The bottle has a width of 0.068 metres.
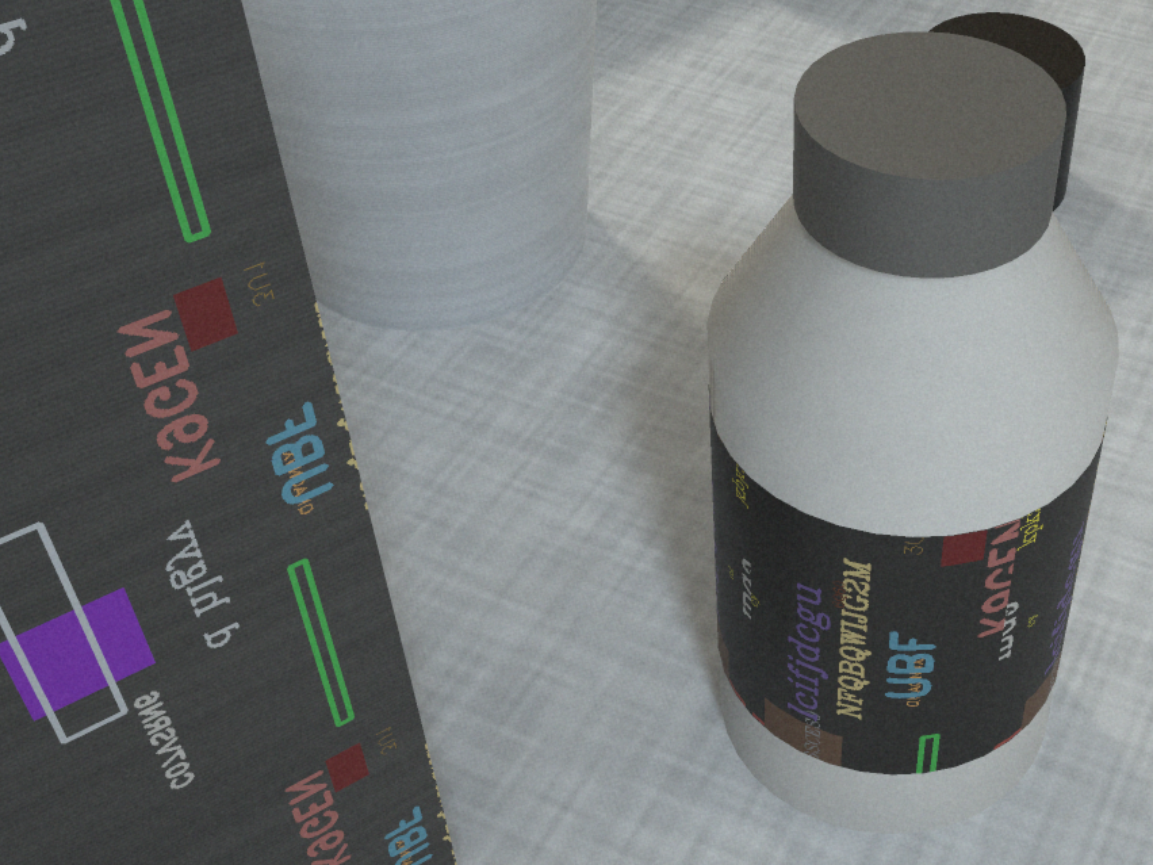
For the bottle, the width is 0.068 metres.
